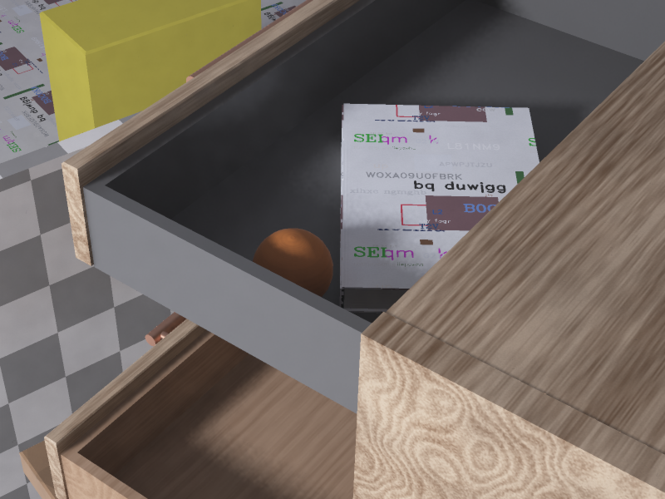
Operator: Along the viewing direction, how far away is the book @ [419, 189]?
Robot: 28 inches
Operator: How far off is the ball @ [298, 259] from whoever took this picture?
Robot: 25 inches
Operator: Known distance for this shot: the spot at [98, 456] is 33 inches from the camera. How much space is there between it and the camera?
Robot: 33 inches
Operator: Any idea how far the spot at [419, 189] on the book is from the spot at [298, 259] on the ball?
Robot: 4 inches
